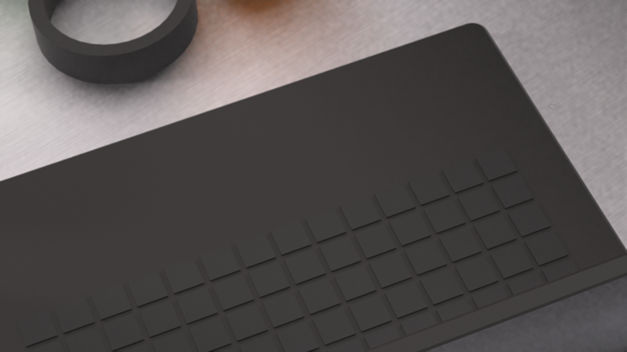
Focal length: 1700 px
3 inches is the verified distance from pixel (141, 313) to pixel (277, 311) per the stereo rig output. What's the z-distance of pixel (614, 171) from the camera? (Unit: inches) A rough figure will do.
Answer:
Roughly 40 inches
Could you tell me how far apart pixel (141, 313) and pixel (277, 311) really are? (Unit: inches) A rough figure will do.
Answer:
3 inches
